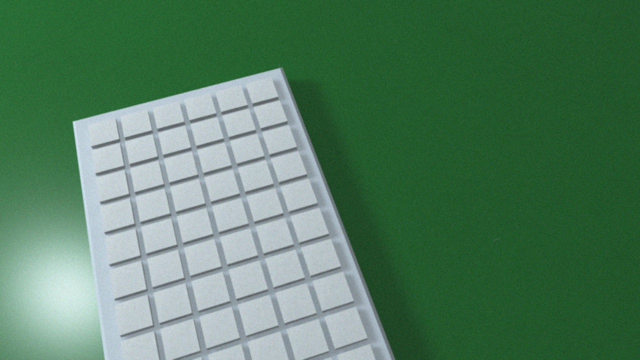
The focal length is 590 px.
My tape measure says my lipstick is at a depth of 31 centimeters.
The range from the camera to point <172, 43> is 39.6 centimeters.
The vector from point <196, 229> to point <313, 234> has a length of 6.1 centimeters.
